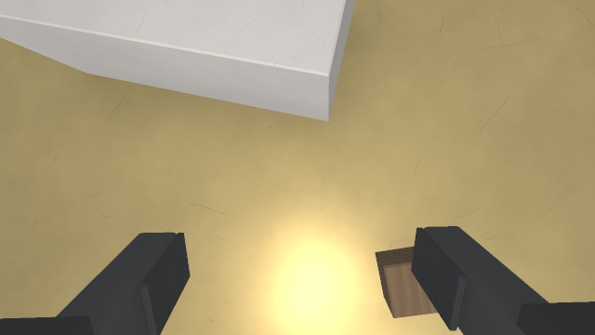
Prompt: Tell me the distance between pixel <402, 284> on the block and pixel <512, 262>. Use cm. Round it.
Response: 8 centimeters

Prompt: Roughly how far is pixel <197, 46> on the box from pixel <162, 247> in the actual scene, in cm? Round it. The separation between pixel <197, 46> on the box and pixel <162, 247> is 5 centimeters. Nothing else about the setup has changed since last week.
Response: 5 centimeters

